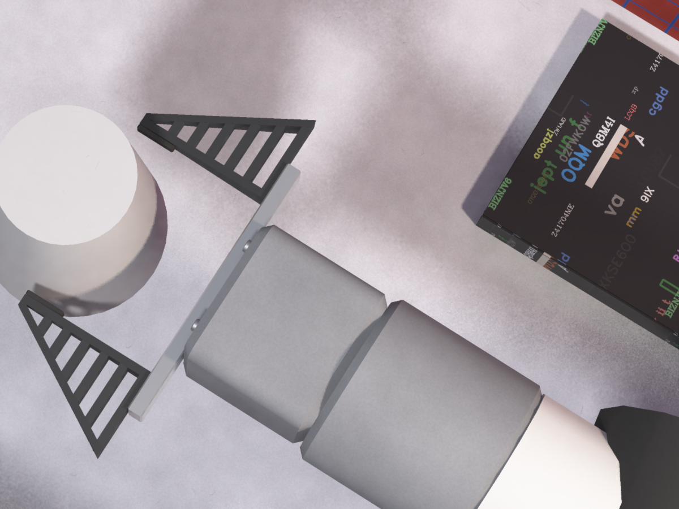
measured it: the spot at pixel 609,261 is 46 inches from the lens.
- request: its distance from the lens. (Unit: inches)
46 inches
